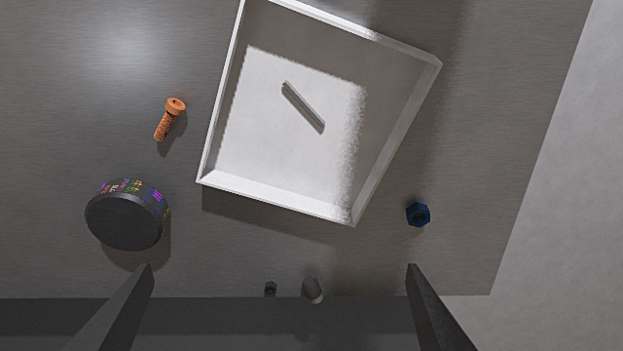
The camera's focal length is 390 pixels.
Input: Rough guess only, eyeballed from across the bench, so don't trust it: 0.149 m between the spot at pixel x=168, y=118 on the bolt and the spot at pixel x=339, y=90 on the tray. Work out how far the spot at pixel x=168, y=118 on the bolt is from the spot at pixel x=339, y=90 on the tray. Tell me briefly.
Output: Roughly 0.172 m.
